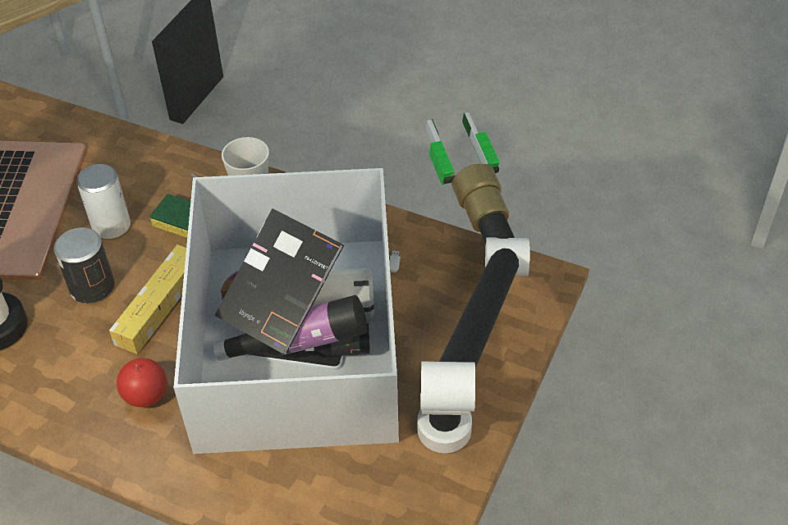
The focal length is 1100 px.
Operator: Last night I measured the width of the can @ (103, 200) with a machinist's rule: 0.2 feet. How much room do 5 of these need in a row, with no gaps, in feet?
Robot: 1
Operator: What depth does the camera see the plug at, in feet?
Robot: 5.6
